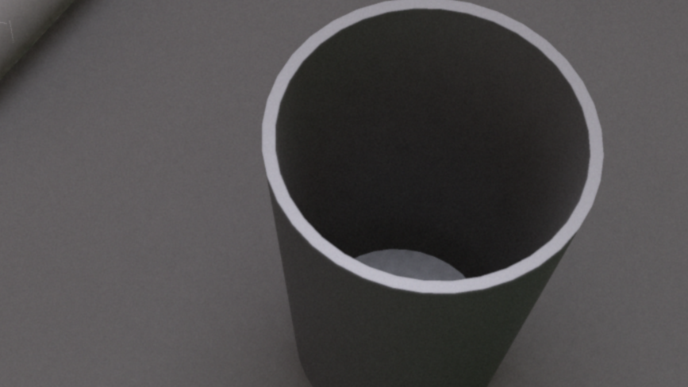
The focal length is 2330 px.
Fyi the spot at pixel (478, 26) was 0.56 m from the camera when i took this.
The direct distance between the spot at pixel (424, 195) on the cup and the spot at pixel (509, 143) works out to 0.041 m.
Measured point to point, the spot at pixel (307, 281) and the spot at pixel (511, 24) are 0.078 m apart.
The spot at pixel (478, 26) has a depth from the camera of 0.56 m.
